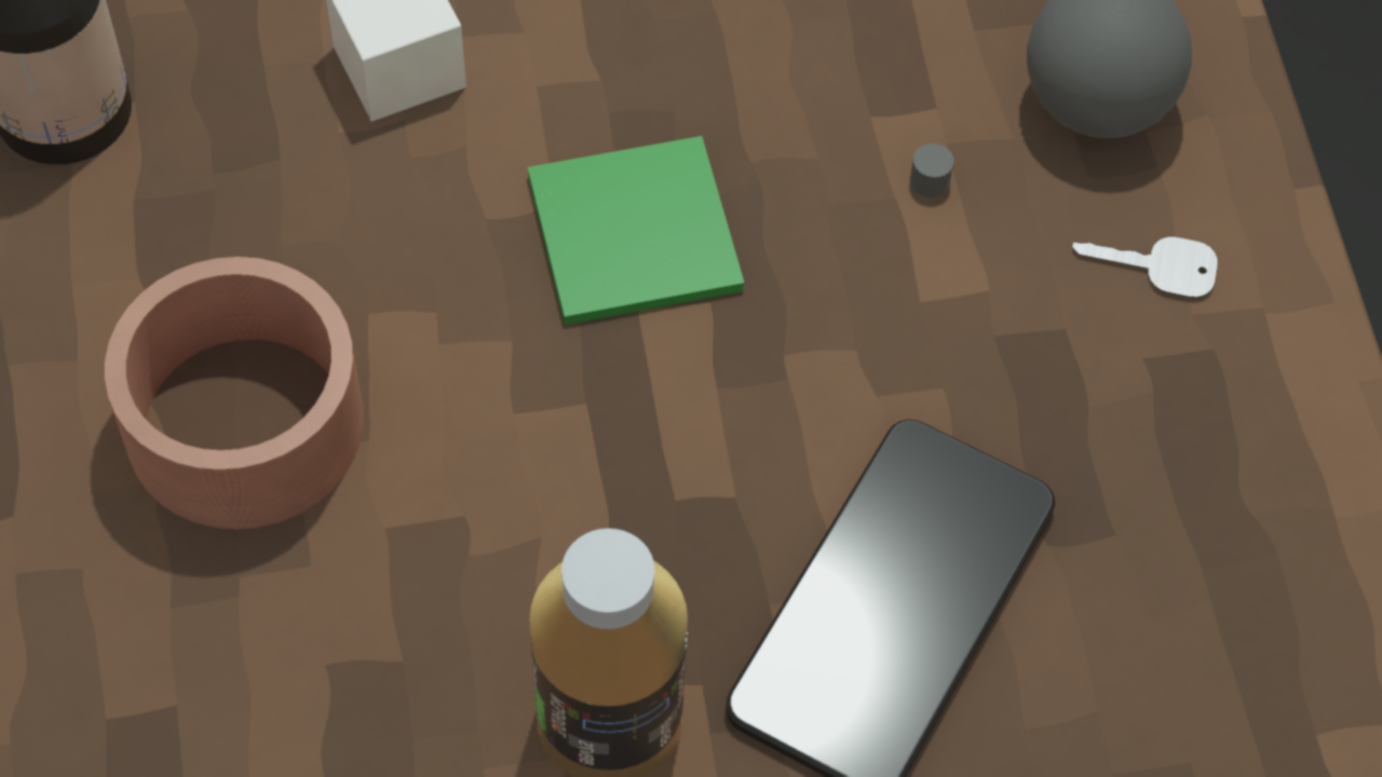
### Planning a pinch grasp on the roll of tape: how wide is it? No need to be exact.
~0.09m

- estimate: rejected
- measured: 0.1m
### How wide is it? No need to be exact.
0.1m

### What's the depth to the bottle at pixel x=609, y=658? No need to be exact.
~0.98m

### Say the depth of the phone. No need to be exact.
~1.1m

